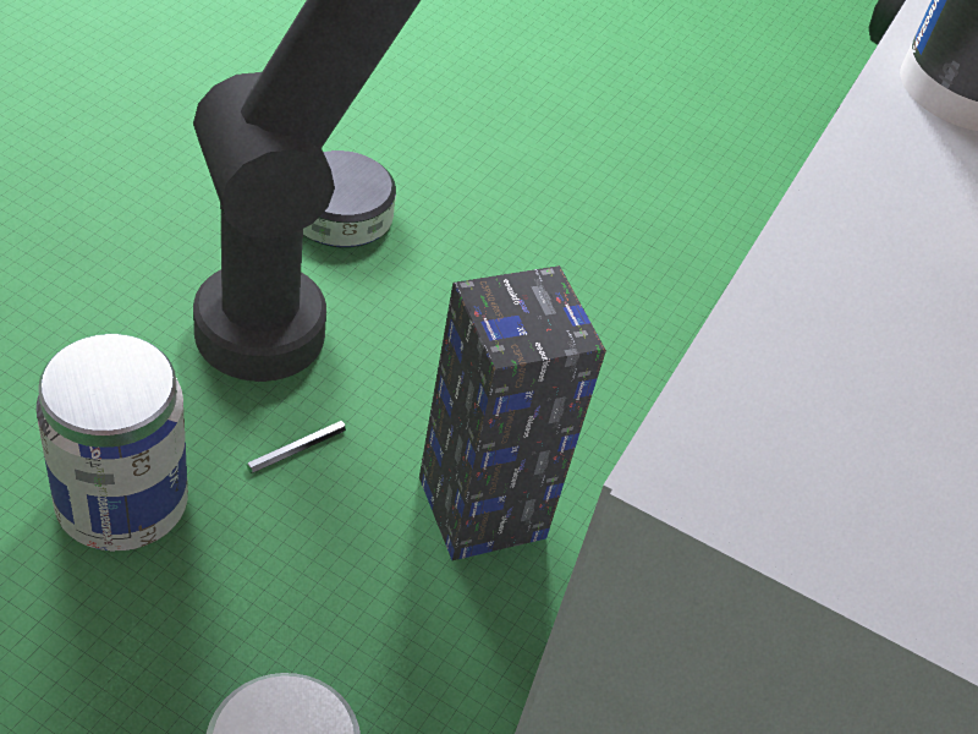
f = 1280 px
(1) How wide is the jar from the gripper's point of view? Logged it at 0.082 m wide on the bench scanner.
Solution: No need to estimate: it's 0.082 m.
